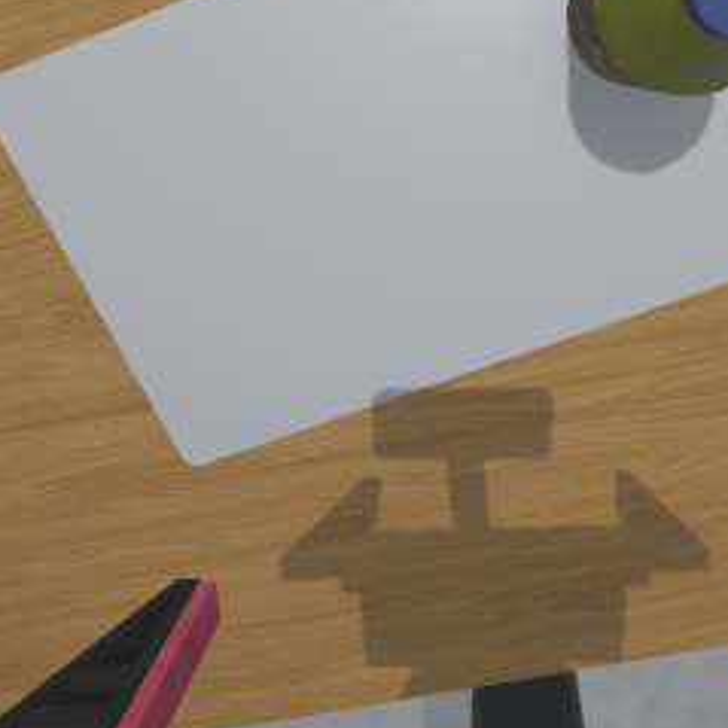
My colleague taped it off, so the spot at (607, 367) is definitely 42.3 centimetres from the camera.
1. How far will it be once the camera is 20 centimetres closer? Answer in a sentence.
That would be 22.3 centimetres.
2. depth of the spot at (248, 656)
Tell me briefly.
52.4 centimetres from the camera.
